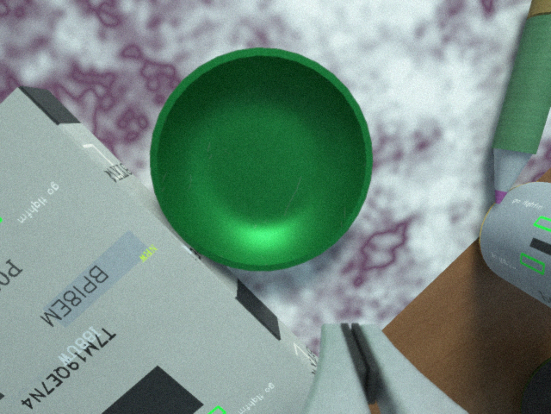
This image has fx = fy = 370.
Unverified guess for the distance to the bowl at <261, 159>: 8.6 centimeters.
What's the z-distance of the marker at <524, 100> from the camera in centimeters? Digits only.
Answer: 16.1
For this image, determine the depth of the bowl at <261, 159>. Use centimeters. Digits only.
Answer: 16.9
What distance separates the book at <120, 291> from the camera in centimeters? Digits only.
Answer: 16
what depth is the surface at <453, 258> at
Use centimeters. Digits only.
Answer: 19.3
